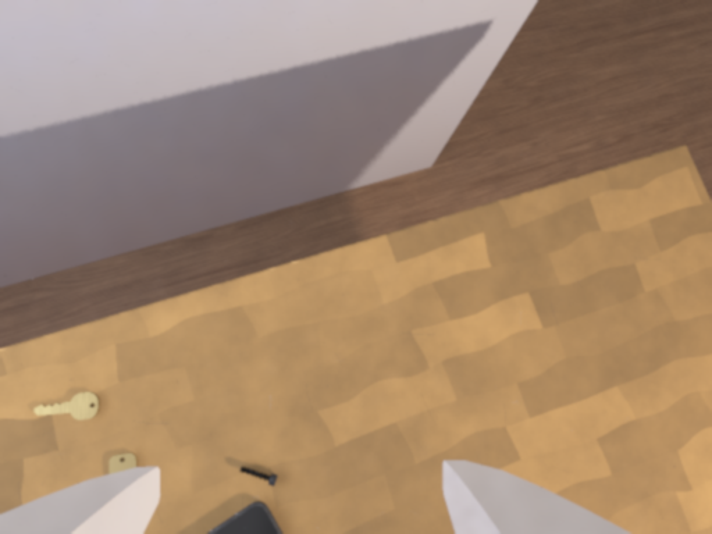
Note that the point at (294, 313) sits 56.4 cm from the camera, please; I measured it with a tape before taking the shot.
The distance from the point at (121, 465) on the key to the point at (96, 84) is 53.6 cm.
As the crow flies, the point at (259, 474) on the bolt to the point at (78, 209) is 85.7 cm.
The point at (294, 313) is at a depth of 56.4 cm.
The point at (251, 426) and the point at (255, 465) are 4.1 cm apart.
